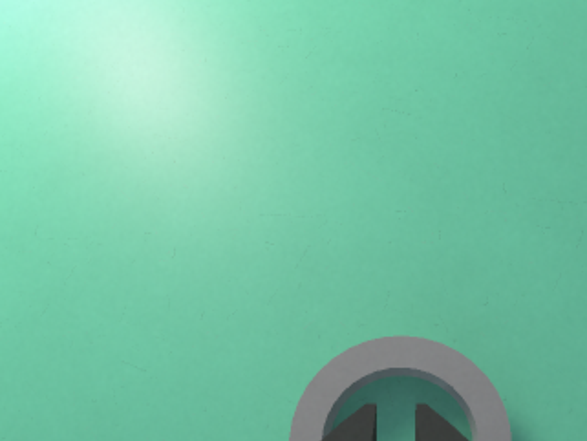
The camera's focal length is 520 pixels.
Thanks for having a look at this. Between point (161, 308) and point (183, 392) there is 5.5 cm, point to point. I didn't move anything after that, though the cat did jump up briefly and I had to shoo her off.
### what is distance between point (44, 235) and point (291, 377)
about 21.9 cm

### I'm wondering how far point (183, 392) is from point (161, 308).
5.5 cm

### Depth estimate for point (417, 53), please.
about 36.3 cm

